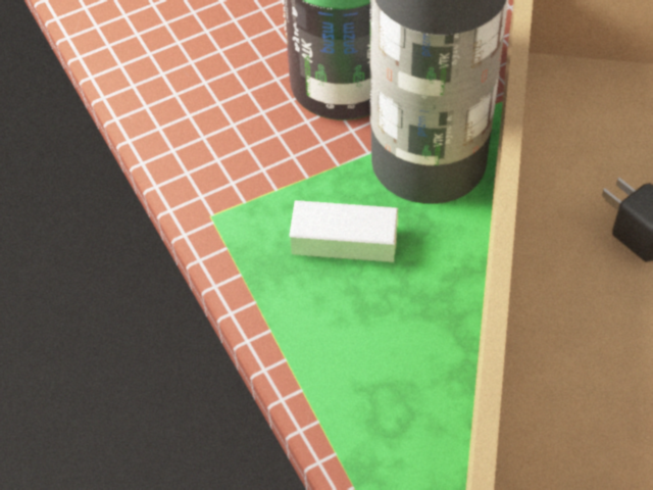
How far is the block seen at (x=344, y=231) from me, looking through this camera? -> Around 72.3 cm
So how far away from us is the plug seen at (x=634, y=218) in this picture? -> Around 70.6 cm
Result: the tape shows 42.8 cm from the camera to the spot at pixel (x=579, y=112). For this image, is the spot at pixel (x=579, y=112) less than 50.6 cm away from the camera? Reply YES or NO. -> YES
